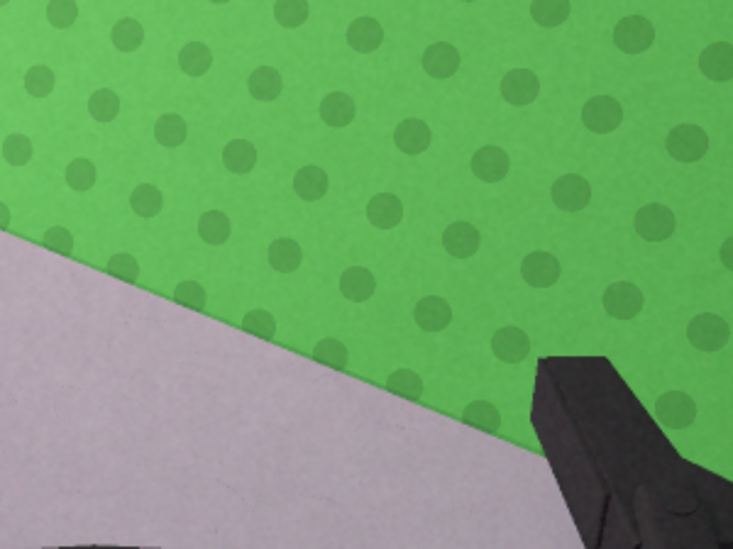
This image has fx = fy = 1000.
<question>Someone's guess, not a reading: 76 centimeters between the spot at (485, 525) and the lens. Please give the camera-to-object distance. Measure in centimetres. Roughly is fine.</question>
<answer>around 123 centimeters</answer>
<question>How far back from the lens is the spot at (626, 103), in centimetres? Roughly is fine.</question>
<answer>around 28 centimeters</answer>
